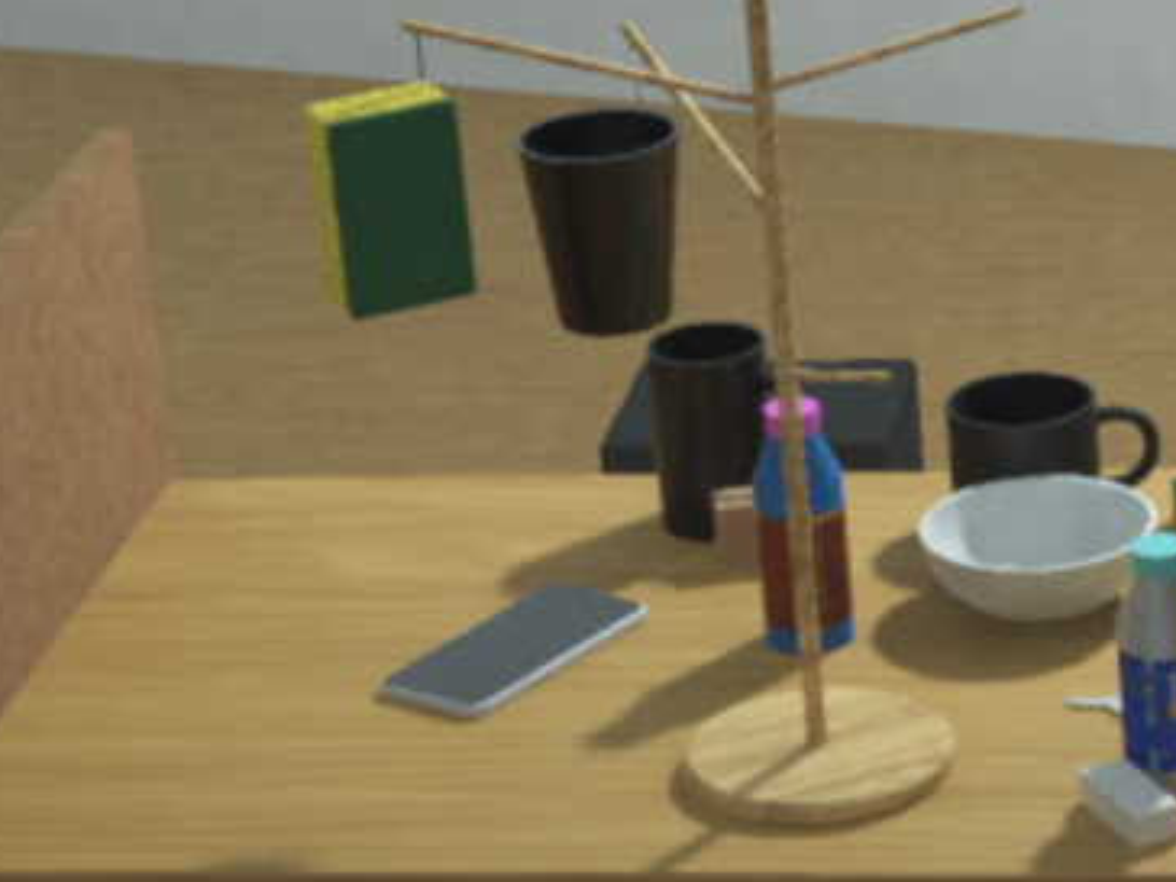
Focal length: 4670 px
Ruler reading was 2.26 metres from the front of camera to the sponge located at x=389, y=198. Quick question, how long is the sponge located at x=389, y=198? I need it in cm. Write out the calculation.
Depth = 226.0 cm (your figure)
Edge pixels: (377, 90), (405, 308)
Size in pixels = √((405 - 377)² + (308 - 90)²) = 220 px
Actual size = depth · size in pixels / focal length = 226.0 · 220 / 4670 = 10.6 cm
